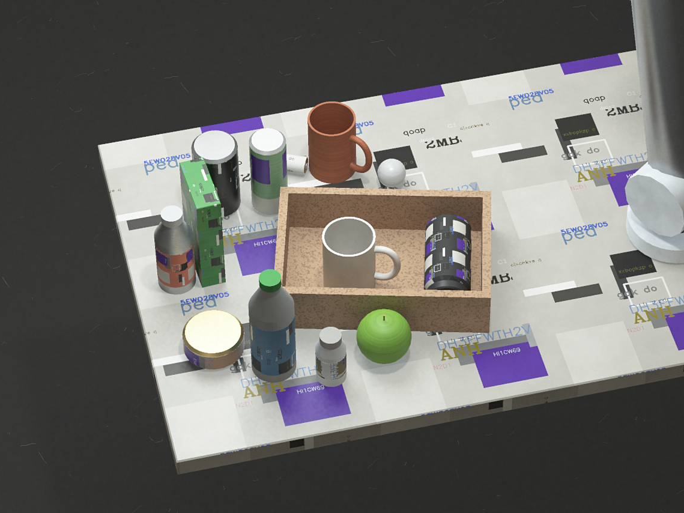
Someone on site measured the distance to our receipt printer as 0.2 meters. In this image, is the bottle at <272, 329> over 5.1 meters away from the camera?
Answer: Nope
